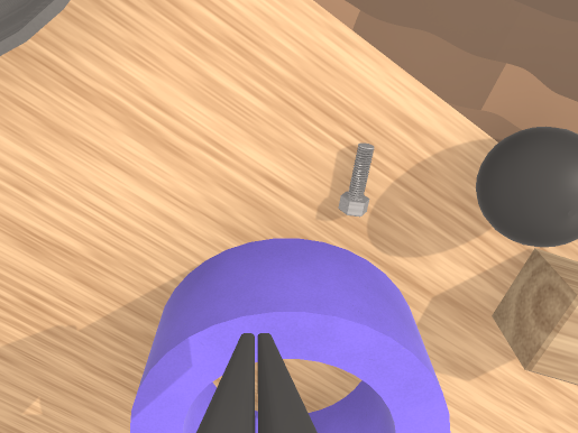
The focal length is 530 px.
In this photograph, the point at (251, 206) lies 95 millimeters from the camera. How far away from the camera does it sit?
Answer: 95 millimeters
